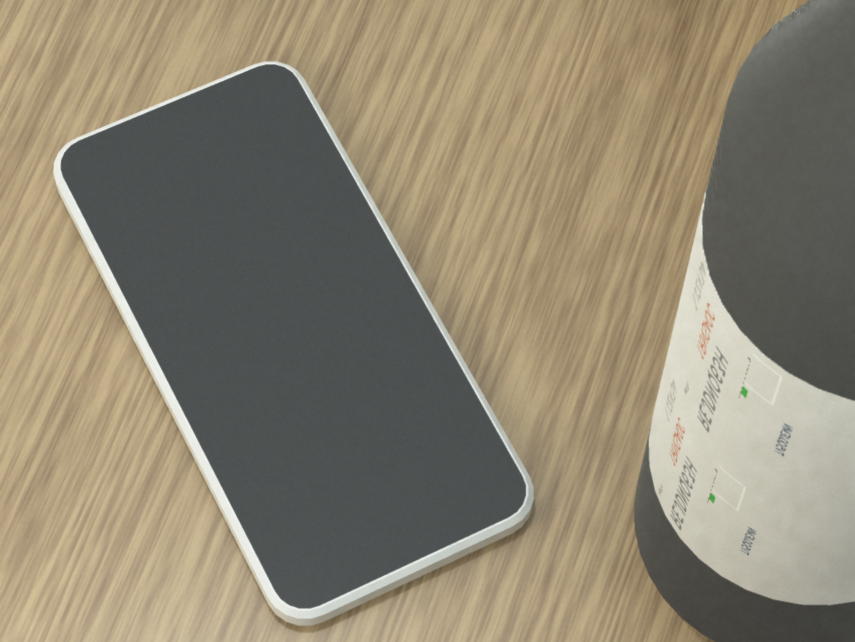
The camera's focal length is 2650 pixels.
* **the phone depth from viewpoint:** 27 in
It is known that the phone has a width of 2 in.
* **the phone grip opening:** 2 in
